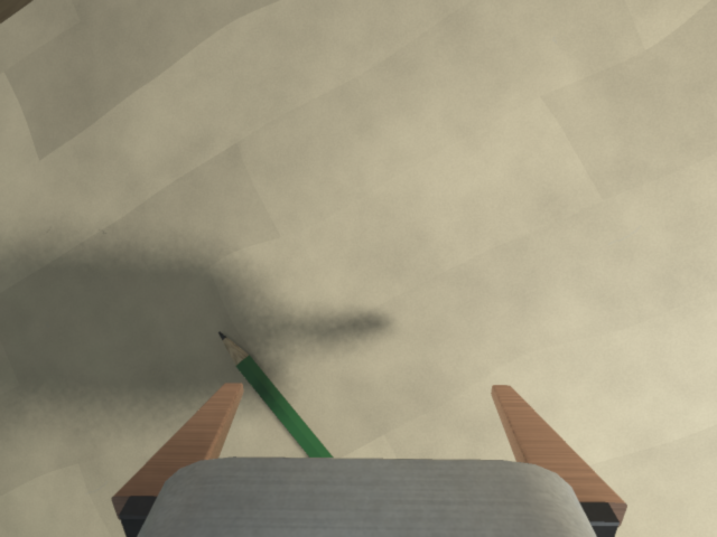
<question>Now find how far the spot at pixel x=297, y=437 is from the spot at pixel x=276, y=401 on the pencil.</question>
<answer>2 cm</answer>
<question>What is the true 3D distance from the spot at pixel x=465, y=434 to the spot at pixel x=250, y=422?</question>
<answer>10.4 cm</answer>
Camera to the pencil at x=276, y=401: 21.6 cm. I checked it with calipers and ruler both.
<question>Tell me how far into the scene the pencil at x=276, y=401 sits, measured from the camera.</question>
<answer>21.6 cm</answer>
